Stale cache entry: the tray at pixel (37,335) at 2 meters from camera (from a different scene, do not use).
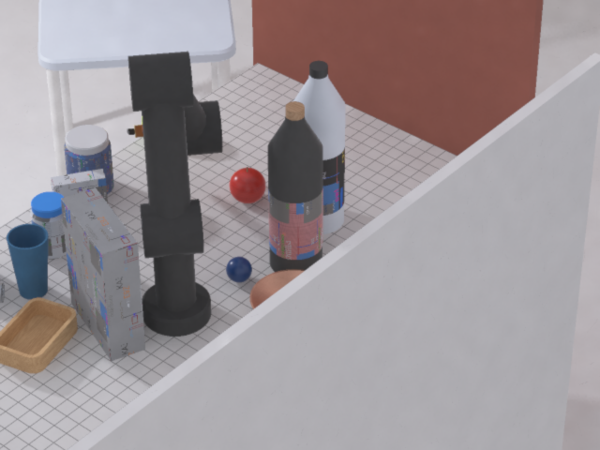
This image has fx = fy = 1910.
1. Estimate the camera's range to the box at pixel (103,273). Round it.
2.9 meters
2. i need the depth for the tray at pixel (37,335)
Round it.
3 meters
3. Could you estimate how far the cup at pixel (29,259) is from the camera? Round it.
3 meters
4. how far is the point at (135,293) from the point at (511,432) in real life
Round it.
0.8 meters
